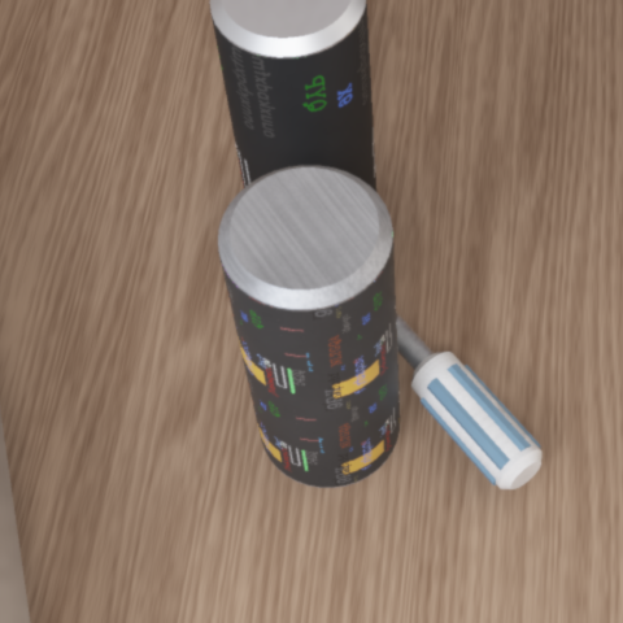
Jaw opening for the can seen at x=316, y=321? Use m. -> The width of the can seen at x=316, y=321 is 0.051 meters.
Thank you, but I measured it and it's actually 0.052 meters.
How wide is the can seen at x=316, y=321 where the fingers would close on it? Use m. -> The width of the can seen at x=316, y=321 is 0.052 meters.
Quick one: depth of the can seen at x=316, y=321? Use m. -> The camera is separated from the can seen at x=316, y=321 by 0.426 meters.
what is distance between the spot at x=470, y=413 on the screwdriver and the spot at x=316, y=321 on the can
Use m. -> The straight-line distance between the spot at x=470, y=413 on the screwdriver and the spot at x=316, y=321 on the can is 0.117 meters.
